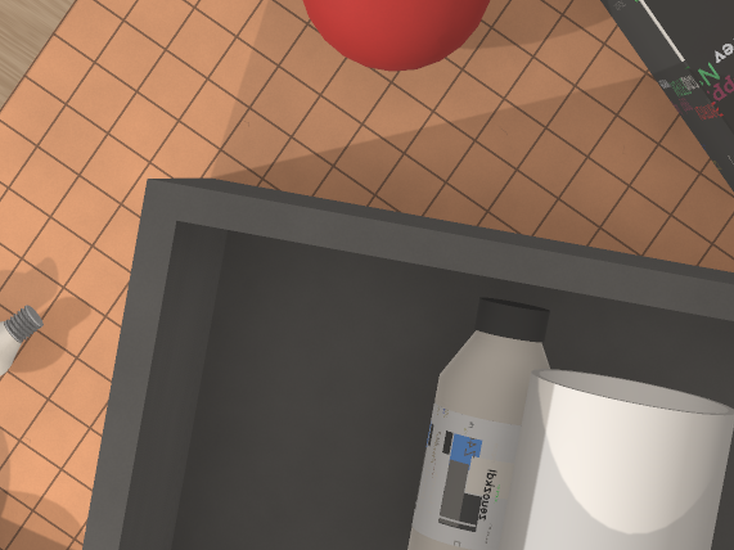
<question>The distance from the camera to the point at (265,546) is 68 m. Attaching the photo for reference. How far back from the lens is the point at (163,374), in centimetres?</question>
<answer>Approx. 55 centimeters</answer>
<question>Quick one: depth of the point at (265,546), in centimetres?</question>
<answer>Roughly 68.4 centimeters. The 68 m figure must have the wrong number or unit.</answer>
